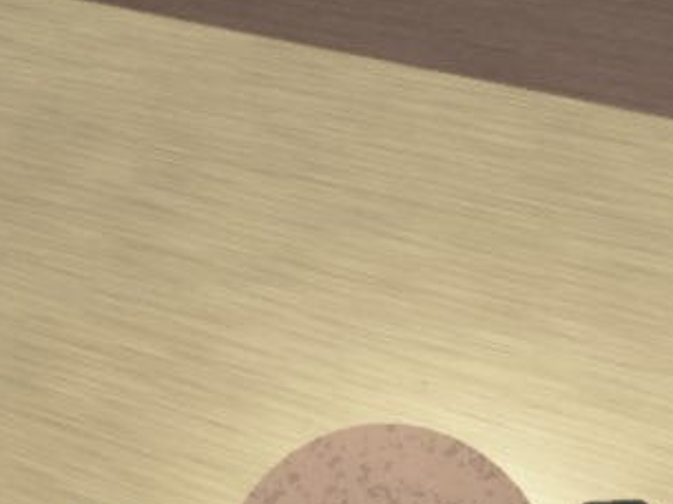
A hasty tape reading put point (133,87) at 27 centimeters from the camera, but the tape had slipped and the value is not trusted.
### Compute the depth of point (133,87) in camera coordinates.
It's roughly 28.9 centimeters from the lens.

